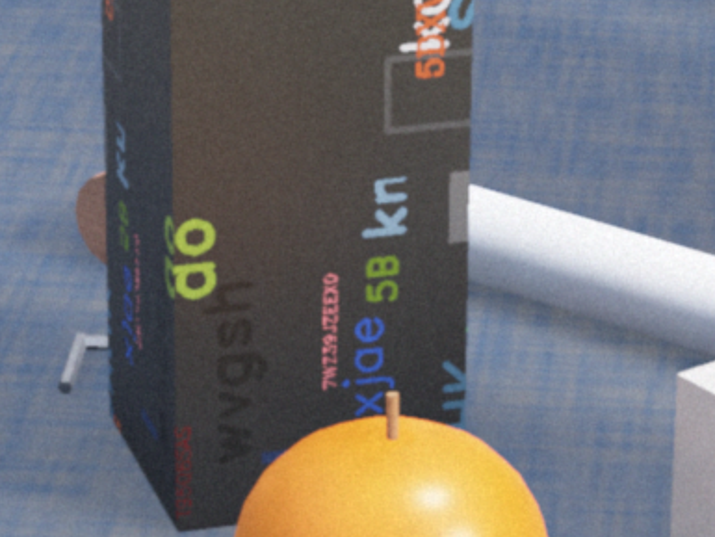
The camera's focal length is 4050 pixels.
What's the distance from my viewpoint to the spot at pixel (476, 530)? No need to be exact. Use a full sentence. The depth of the spot at pixel (476, 530) is 0.84 m.
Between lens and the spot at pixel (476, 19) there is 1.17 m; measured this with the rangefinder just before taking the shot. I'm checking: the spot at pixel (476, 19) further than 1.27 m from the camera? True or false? False.
